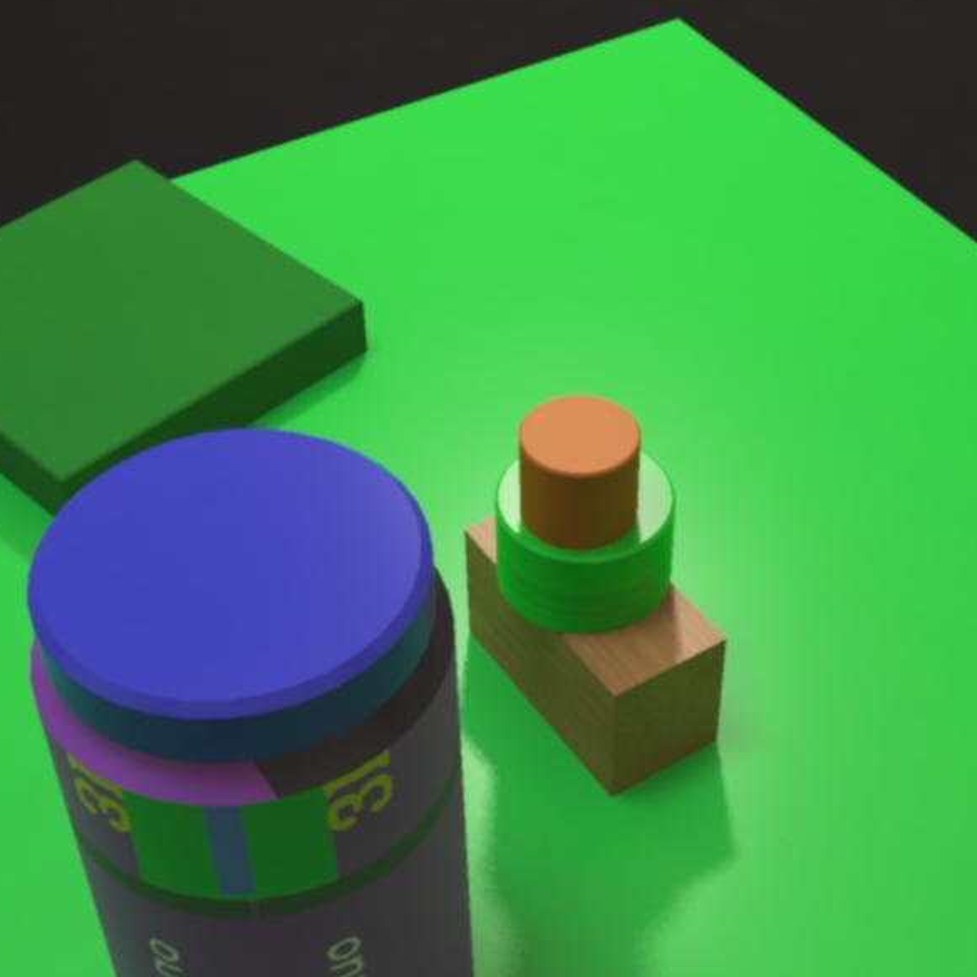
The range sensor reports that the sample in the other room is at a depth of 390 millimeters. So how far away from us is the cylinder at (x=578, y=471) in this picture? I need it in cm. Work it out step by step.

Real span ≈ 2.6 cm
Opposite edges: (520, 473), (639, 473)
Span in pixels = 639 - 520 = 119 px
Focal length ≈ 1850 px
Depth = focal length · real span / span in pixels = 1850 · 2.6 / 119 = 40.4 cm
